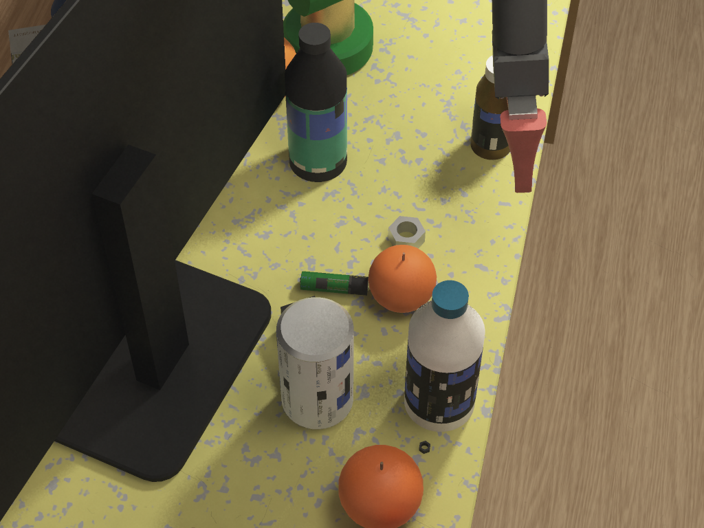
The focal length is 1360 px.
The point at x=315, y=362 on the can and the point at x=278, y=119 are 40.2 cm apart.
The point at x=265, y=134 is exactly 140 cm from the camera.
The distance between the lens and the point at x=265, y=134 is 140 cm.
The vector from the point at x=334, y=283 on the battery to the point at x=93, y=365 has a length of 25.7 cm.
